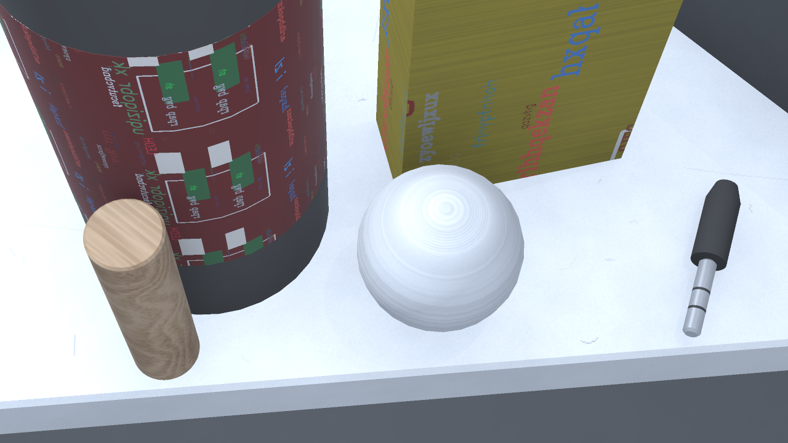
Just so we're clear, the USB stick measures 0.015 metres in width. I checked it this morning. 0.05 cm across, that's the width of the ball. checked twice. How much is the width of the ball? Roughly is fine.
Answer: 0.05 cm can't be right. It looks like about 0.05 metres.
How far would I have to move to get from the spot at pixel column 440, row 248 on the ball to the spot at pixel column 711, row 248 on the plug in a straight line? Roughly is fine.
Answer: 0.11 metres
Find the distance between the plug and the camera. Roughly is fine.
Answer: 0.43 metres
